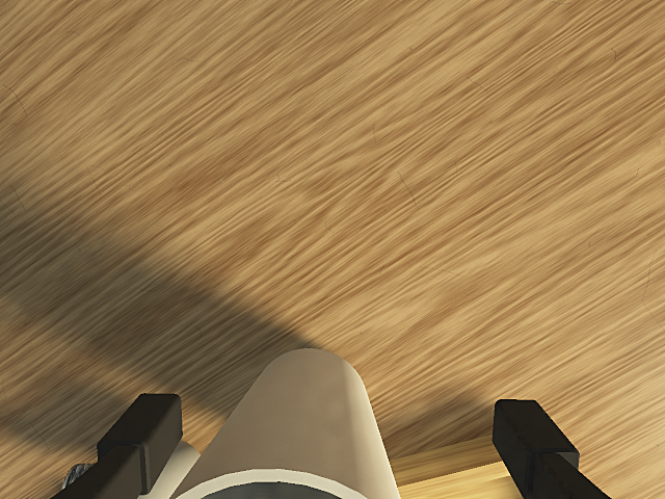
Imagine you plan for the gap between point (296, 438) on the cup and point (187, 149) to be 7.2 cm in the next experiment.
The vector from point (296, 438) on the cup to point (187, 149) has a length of 11.8 cm.
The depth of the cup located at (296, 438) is 11.5 cm.
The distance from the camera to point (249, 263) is 18.9 cm.
